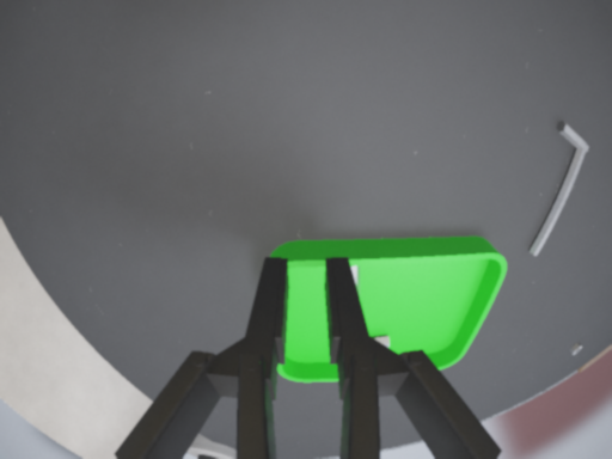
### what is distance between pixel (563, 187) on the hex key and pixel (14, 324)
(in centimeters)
64.1 centimetres

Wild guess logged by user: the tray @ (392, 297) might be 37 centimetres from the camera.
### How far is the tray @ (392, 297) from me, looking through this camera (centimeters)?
14.7 centimetres

